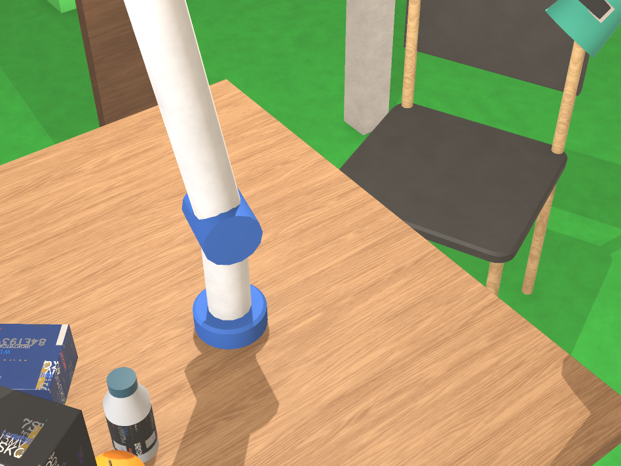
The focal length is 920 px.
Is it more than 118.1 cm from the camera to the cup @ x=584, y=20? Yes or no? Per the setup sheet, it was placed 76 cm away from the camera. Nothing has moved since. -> no
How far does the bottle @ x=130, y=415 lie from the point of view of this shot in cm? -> 69 cm
